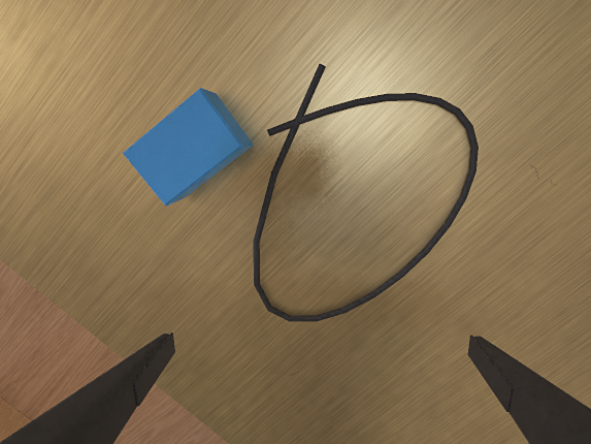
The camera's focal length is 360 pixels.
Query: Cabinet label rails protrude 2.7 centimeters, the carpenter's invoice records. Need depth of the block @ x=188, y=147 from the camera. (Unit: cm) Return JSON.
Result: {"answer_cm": 17.9}
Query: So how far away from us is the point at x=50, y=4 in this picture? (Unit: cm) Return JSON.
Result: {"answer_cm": 19.5}
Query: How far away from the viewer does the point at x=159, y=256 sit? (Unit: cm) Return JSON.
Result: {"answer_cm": 22.4}
